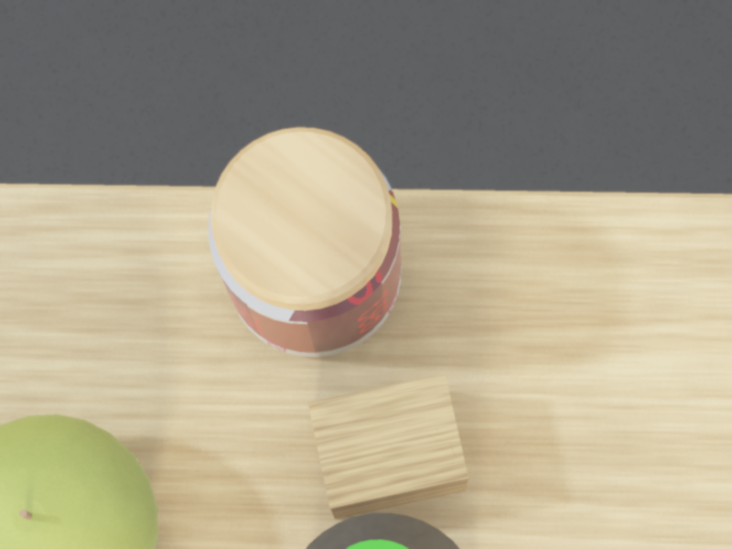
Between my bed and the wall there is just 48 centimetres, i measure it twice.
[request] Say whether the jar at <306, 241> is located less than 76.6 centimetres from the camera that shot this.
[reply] Yep.
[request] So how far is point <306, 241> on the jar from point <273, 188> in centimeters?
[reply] About 2.1 centimetres.
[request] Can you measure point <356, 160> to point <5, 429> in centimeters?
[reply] About 15.2 centimetres.
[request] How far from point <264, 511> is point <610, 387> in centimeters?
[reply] About 13.4 centimetres.
